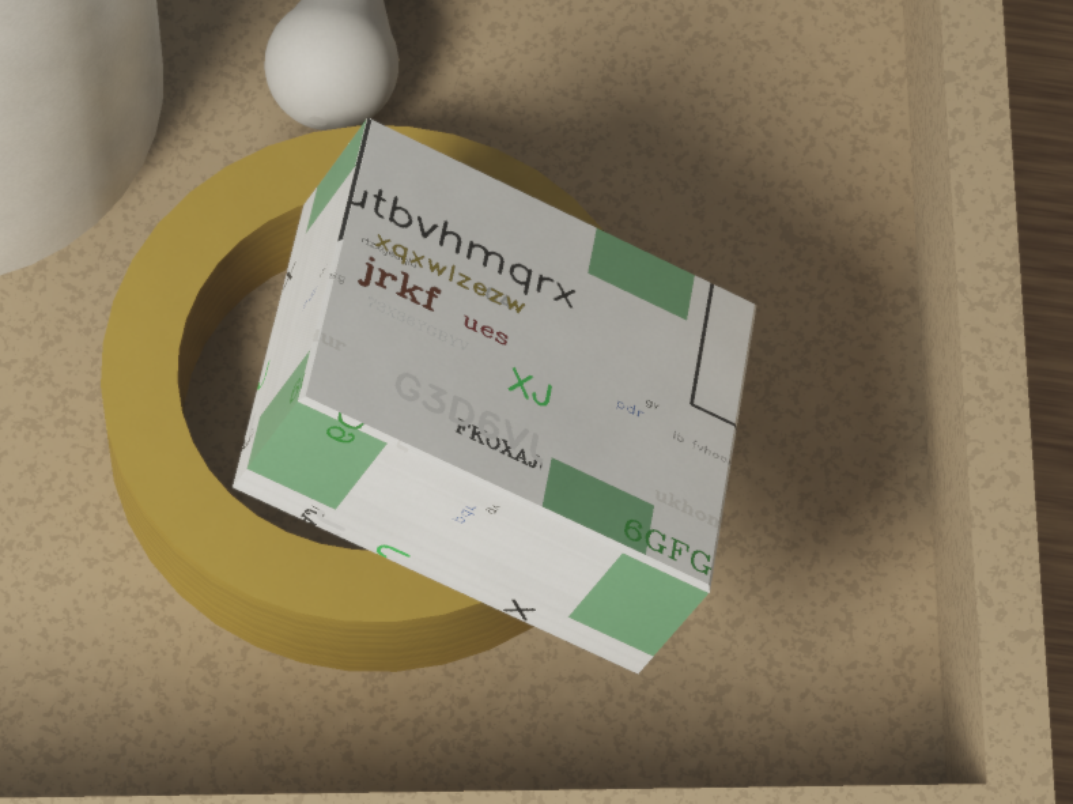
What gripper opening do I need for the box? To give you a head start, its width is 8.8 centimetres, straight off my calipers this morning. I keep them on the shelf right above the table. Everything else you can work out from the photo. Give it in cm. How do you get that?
Physical size = 8.8 cm, as given
There's nothing to calculate: the width is 8.8 cm.
